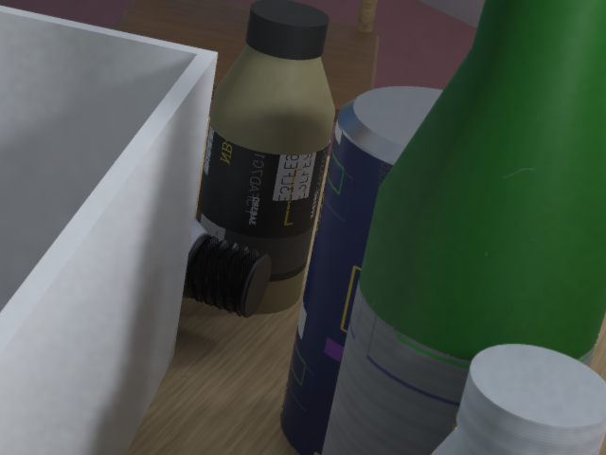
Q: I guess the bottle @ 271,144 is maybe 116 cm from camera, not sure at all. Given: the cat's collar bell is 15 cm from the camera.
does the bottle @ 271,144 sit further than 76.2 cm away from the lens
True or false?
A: False
